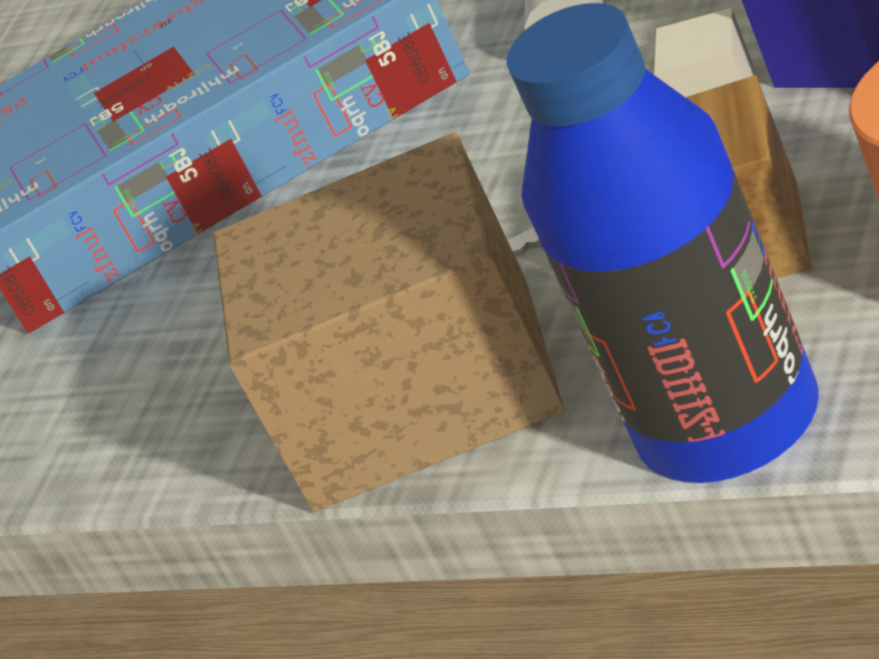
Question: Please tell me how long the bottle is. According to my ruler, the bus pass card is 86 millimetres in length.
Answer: 129 millimetres.

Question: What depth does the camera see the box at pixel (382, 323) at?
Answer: 684 millimetres.

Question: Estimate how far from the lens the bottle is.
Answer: 621 millimetres.

